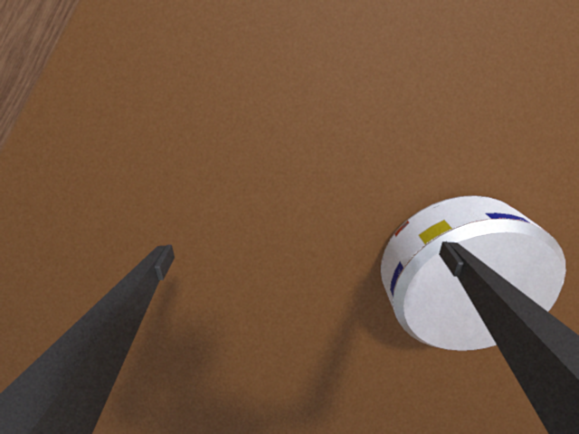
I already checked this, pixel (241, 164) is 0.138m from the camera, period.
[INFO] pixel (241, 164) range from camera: 0.138m
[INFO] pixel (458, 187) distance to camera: 0.143m
